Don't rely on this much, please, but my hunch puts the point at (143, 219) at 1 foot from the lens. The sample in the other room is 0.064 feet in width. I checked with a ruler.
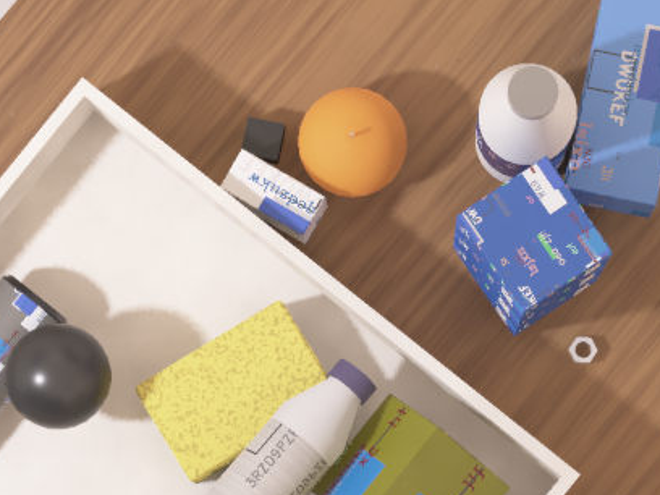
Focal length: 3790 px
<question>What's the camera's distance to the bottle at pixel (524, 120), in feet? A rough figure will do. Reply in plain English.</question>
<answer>I'd say 7 feet.</answer>
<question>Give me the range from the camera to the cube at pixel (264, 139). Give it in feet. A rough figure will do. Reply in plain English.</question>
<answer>I'd say 8 feet.</answer>
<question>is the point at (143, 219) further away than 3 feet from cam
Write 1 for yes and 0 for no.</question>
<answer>1</answer>
